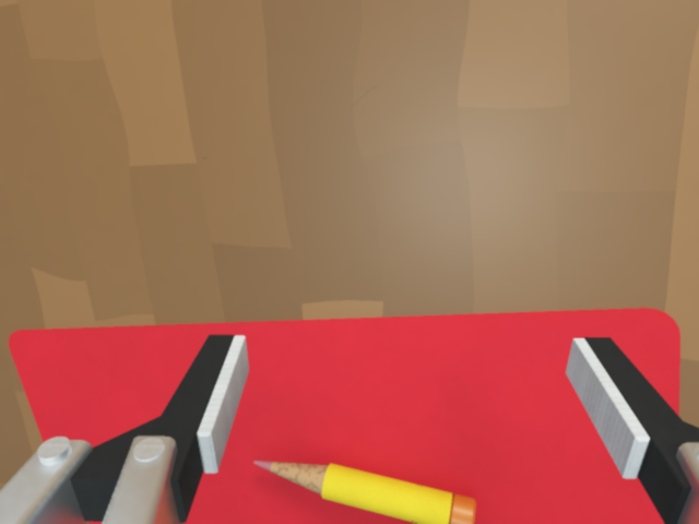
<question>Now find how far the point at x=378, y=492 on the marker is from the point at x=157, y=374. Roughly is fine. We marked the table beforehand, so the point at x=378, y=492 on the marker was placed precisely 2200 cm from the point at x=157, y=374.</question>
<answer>Roughly 12 cm. The 2200 cm figure must have the wrong number or unit.</answer>
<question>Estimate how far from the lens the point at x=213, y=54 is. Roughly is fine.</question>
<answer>20 cm</answer>
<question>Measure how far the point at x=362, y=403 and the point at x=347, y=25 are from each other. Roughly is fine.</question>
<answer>15 cm</answer>
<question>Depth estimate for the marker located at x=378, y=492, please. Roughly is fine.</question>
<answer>22 cm</answer>
